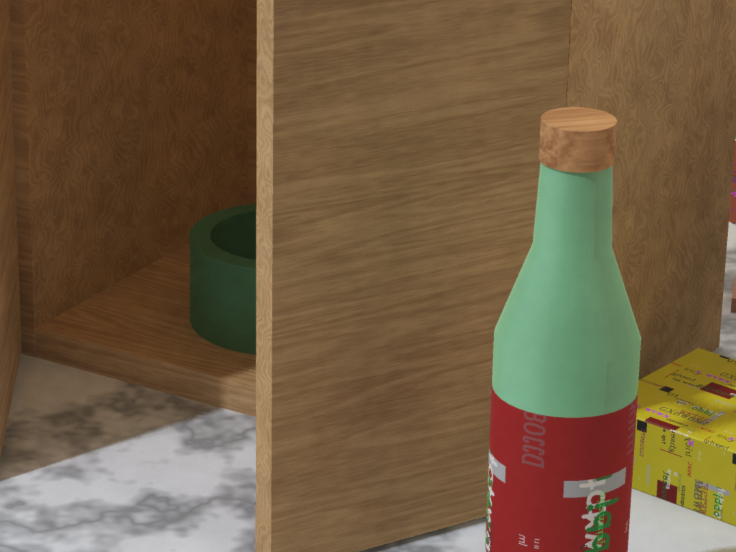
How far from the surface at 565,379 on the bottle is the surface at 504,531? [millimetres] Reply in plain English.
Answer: A straight line from the surface at 565,379 on the bottle to the surface at 504,531 would be 78 millimetres long.
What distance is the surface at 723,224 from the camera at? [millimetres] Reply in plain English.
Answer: The surface at 723,224 has a depth from the camera of 1354 millimetres.
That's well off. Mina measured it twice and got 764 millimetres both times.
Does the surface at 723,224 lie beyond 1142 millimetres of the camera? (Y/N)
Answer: N
